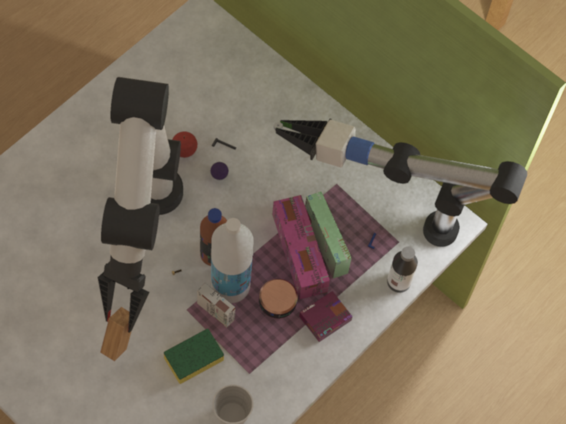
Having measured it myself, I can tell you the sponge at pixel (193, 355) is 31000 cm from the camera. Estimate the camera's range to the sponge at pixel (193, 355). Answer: About 298 cm, going by the photo. Is 31000 cm a typo?
